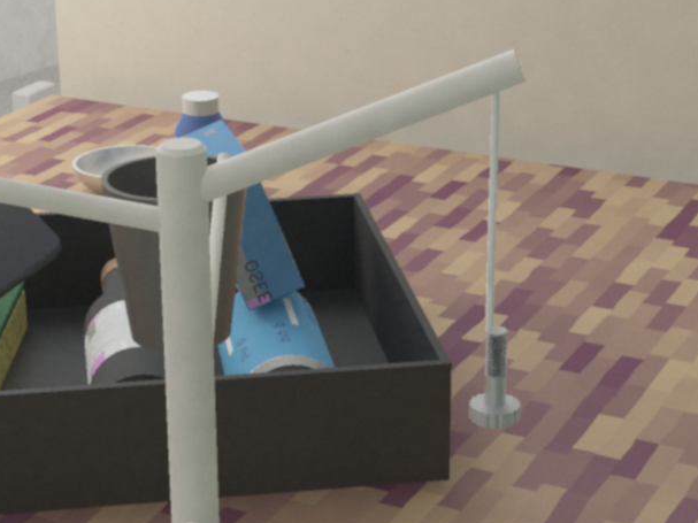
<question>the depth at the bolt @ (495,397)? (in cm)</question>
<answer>67.5 cm</answer>
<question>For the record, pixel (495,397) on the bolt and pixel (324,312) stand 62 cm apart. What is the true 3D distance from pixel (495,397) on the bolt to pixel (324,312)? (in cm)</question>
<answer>62 cm</answer>
